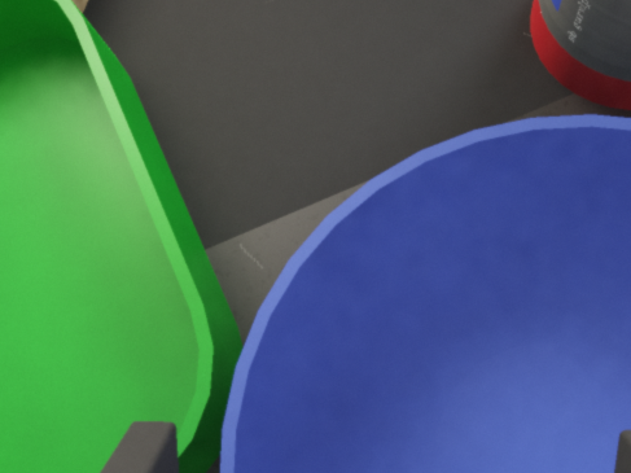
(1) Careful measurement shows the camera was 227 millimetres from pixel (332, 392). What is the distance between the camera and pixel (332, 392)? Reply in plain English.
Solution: The depth is 227 millimetres.
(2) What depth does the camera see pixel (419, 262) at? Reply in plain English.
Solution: It's 235 millimetres away.
